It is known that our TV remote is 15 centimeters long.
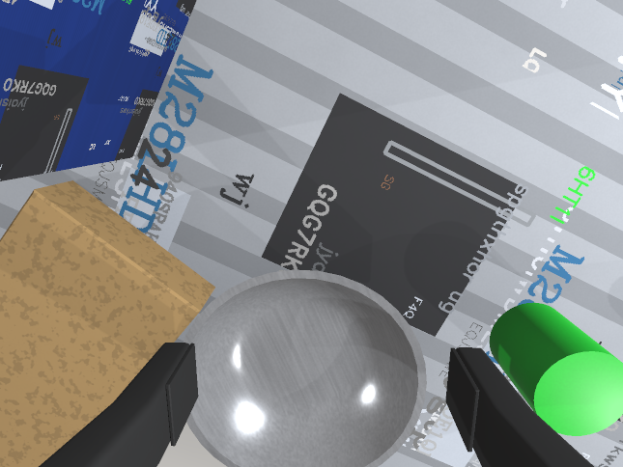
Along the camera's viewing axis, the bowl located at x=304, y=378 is 17.1 centimeters out.
